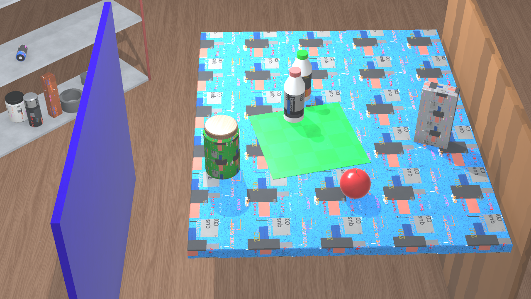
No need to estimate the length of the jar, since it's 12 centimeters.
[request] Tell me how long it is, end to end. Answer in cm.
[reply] 12 centimeters
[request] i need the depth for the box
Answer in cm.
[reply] About 152 centimeters
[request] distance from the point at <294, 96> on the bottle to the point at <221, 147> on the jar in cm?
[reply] About 22 centimeters
